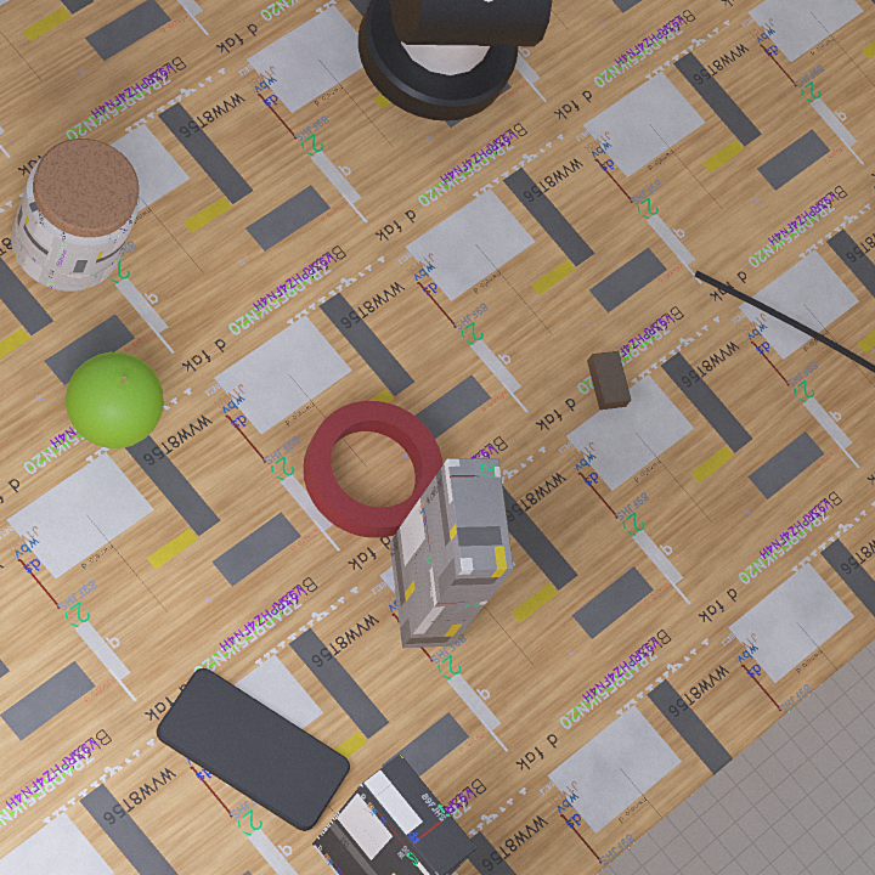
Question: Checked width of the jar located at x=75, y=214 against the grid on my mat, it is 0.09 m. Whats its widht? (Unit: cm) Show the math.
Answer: Real span ≈ 9.0 cm, as given
No estimate is needed, so the answer is 9.0 cm.
